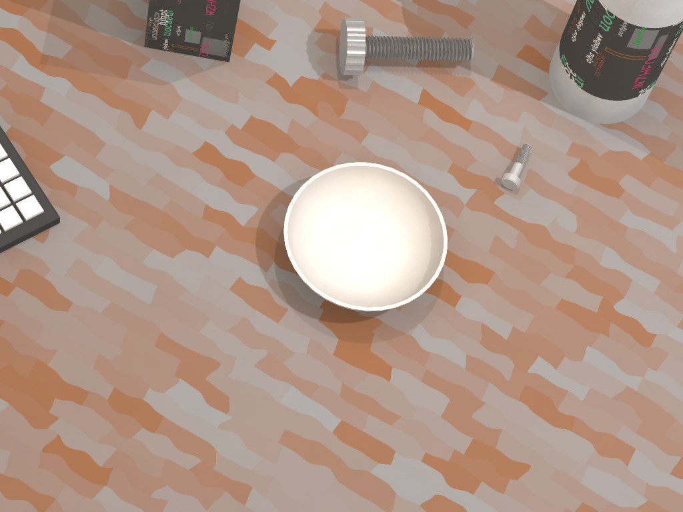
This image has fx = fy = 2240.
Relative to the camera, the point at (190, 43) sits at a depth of 185cm.
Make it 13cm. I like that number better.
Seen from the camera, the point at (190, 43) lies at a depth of 185cm.
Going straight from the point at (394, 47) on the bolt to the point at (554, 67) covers 14cm.
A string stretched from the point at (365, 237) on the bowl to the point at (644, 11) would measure 29cm.
